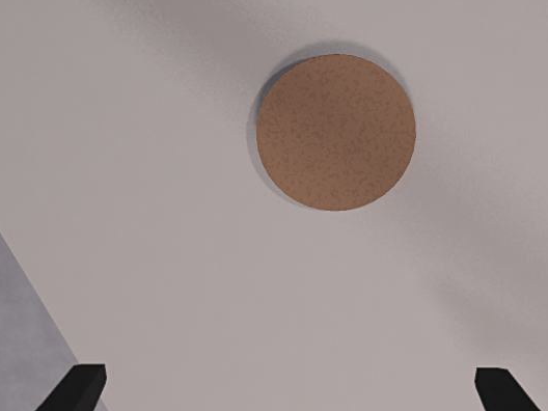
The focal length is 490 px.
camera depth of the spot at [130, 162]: 12.9 inches
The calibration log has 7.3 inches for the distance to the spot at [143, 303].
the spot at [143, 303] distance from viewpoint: 7.3 inches
